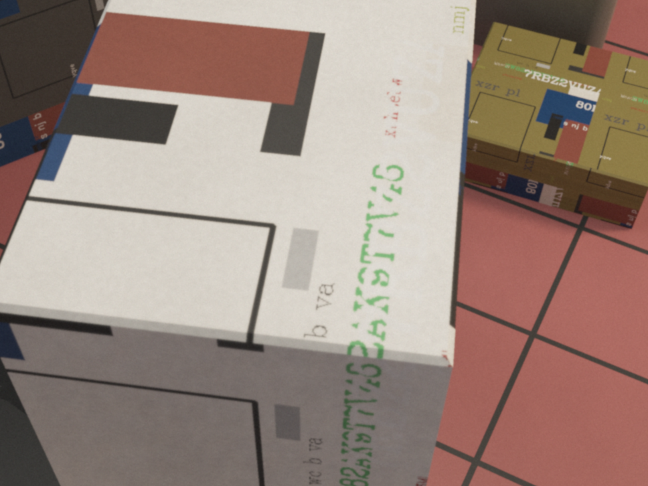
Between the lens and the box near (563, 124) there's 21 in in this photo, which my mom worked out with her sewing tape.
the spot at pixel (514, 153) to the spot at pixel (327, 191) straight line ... 15 in
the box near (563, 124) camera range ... 21 in
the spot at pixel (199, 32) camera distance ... 8 in
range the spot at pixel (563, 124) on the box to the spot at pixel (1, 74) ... 12 in
